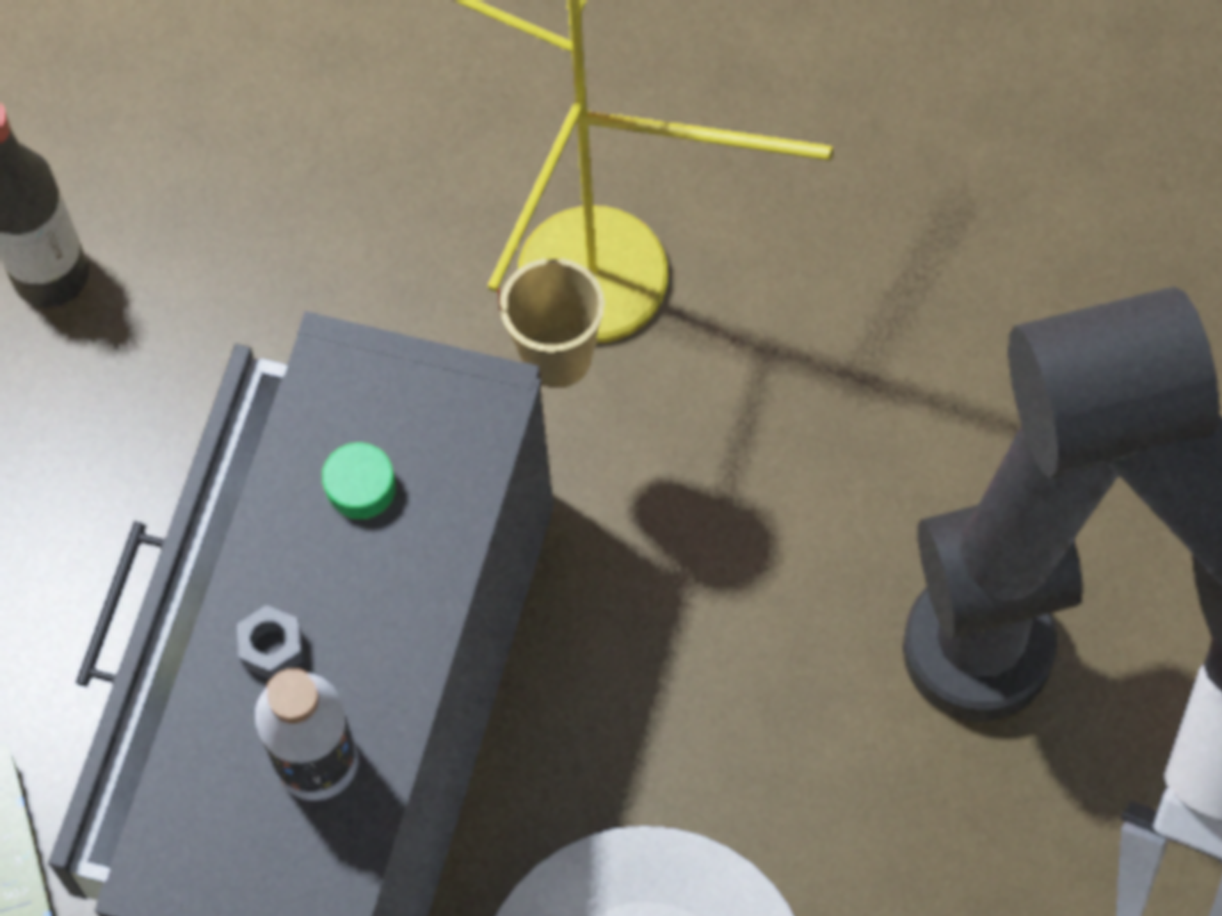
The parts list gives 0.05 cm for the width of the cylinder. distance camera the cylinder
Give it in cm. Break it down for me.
0.05 cm can't be right, so I'll go by the picture.
Physical size ~ 4.6 cm
Edge pixels: (323, 480), (394, 480)
Size in pixels = 394 - 323 = 71 px
Focal length ~ 2980 px
Depth = focal length * physical size / size in pixels = 2980 * 4.6 / 71 = 193.1 cm
